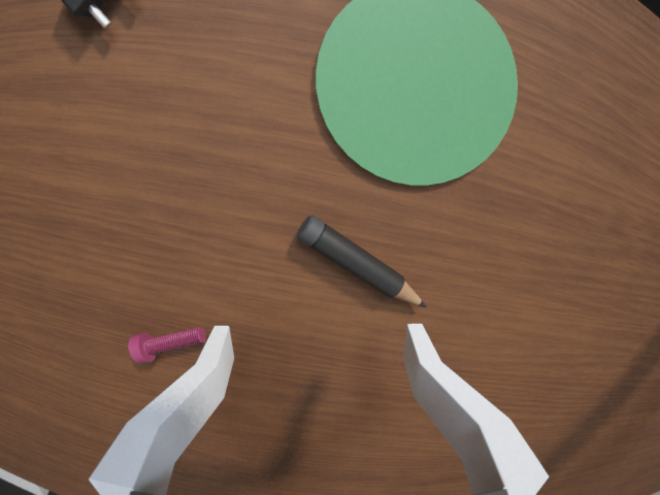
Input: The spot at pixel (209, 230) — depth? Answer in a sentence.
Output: The z-distance from the camera to the spot at pixel (209, 230) is 7.6 in.
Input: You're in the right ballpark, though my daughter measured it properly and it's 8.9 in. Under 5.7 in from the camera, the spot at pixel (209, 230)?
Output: no
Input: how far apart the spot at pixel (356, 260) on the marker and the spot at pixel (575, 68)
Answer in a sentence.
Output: The straight-line distance between the spot at pixel (356, 260) on the marker and the spot at pixel (575, 68) is 7.4 in.
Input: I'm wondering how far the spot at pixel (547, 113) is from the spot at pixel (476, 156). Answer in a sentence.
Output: In the real scene, the spot at pixel (476, 156) and the spot at pixel (547, 113) are separated by 2.3 in, point to point.
